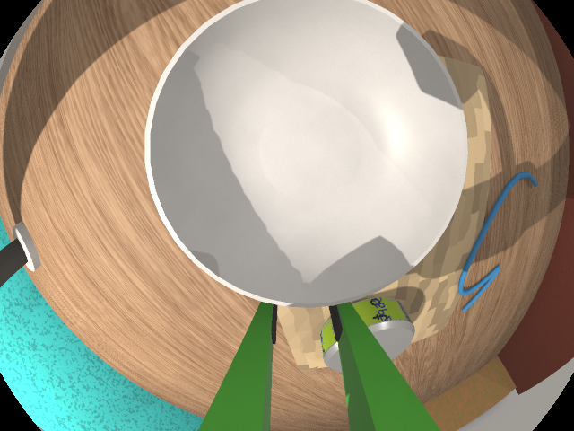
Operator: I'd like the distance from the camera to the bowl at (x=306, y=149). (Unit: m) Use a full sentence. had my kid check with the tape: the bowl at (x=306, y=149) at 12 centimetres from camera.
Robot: The bowl at (x=306, y=149) has a depth from the camera of 0.12 metres.
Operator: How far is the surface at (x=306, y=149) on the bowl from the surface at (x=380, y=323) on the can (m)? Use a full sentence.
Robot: The straight-line distance between the surface at (x=306, y=149) on the bowl and the surface at (x=380, y=323) on the can is 0.148 metres.
